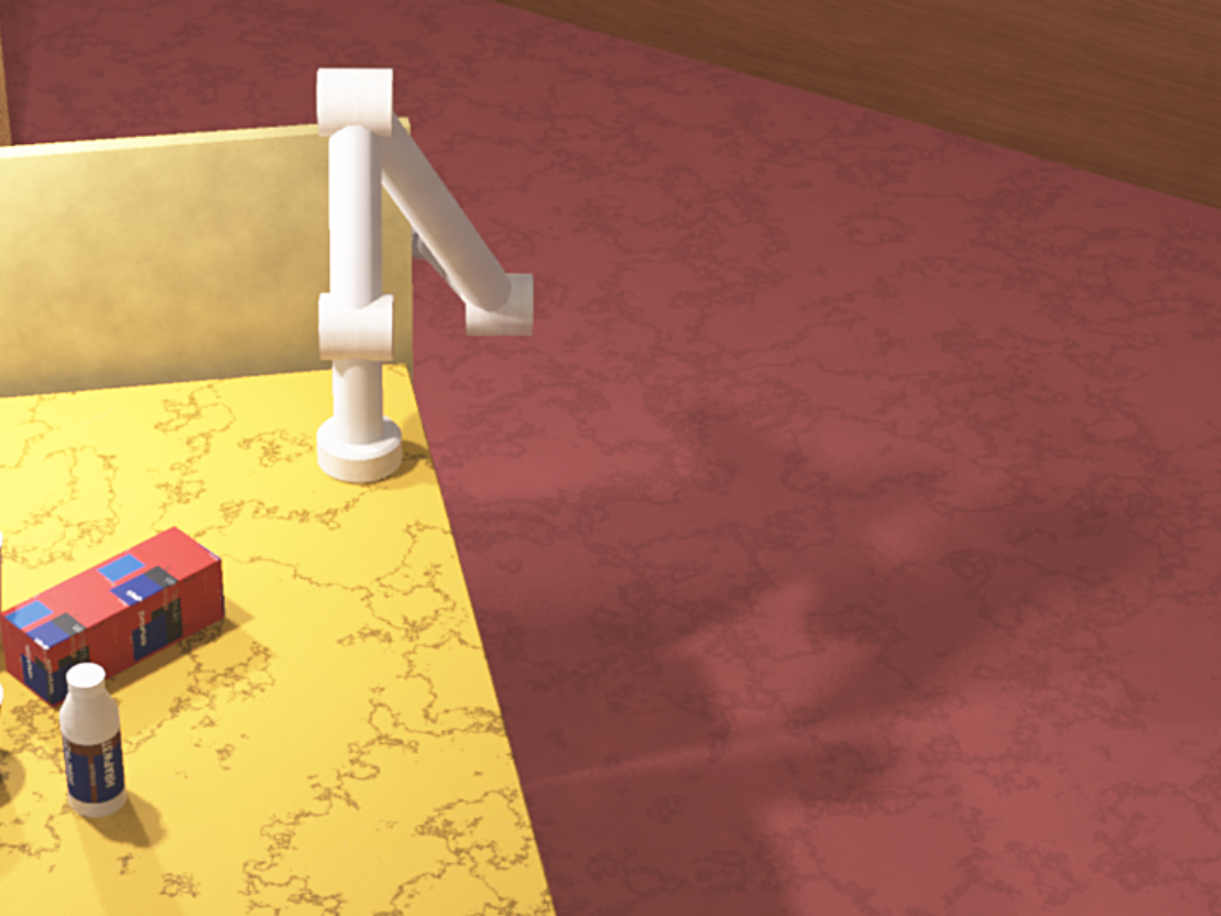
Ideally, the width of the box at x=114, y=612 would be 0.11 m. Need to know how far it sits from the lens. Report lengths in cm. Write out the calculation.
Physical span: about 9.6 cm
Edges: (90, 567), (137, 662)
Span in the image = sqrt((137 - 90)^2 + (662 - 567)^2) = 106 px
Focal length: about 2830 px
Depth = focal length * physical span / span in the image = 2830 * 9.6 / 106 = 256.3 cm
